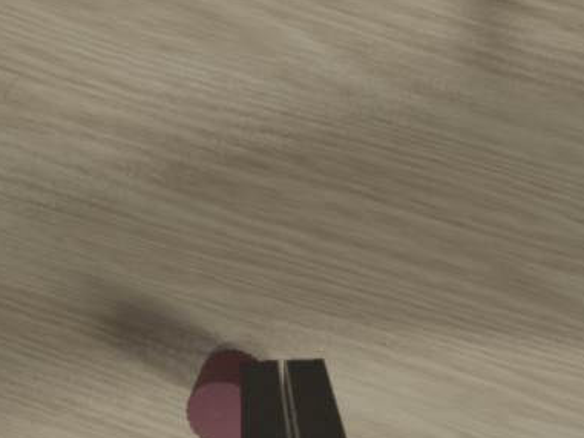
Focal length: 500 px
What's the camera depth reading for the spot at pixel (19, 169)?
182 mm

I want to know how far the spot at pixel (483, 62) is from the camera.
165 mm

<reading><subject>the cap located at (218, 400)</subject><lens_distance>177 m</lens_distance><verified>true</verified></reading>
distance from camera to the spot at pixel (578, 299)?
184 mm

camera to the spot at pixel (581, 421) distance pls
197 mm

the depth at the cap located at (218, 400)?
It looks closer to 177 mm, so I'd double-check that 177 m.

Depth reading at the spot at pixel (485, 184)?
175 mm

